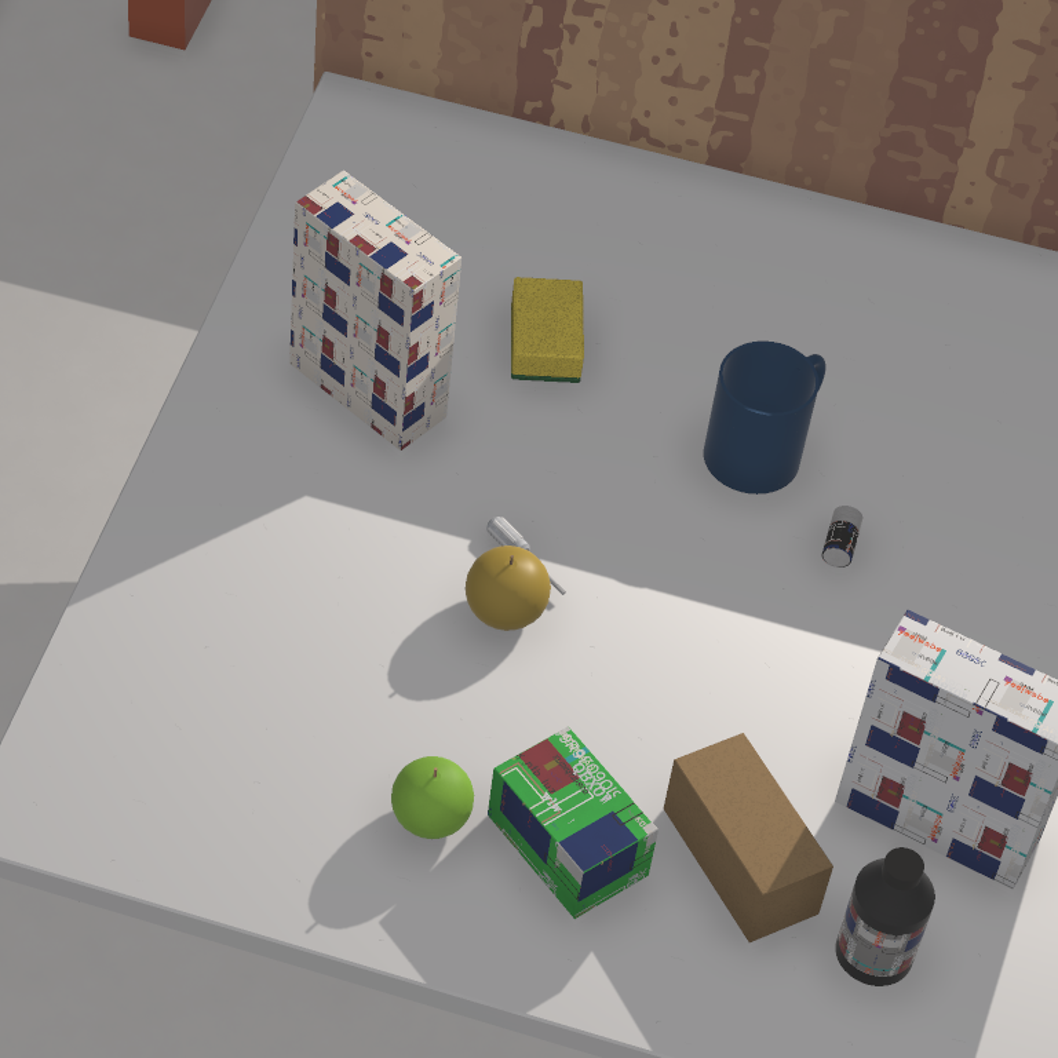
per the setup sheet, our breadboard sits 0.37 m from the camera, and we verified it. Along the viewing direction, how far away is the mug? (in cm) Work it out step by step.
True size ~ 13.4 cm
Endpoints: (739, 491), (779, 344)
Size in the image = sqrt((779 - 739)**2 + (491 - 344)**2) = 152 px
Focal length ~ 2950 px
Distance from the camera = focal length * true size / size in the image = 2950 * 13.4 / 152 = 260.1 cm
